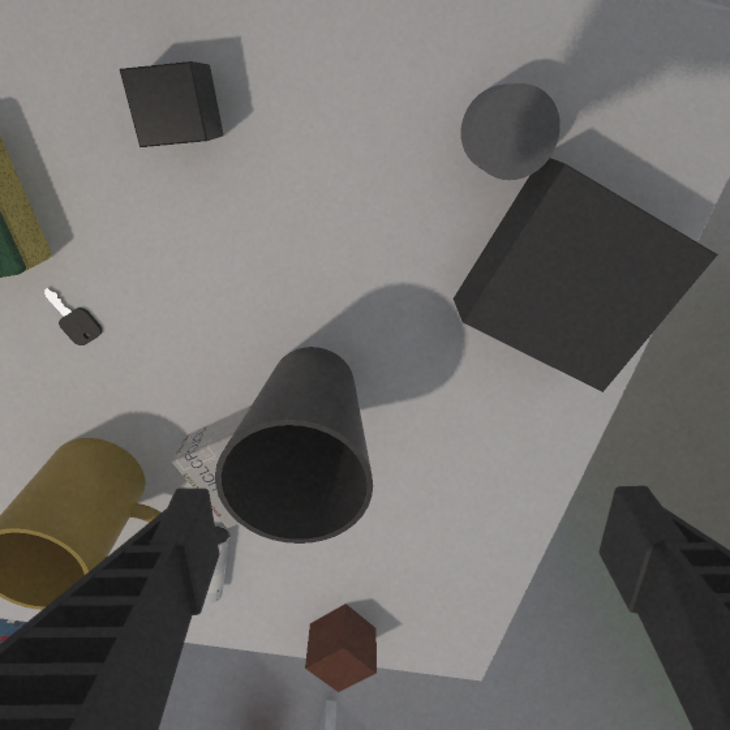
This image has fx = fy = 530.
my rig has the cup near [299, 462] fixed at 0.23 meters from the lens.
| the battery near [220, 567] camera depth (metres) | 0.29 |
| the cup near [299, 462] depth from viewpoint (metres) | 0.23 |
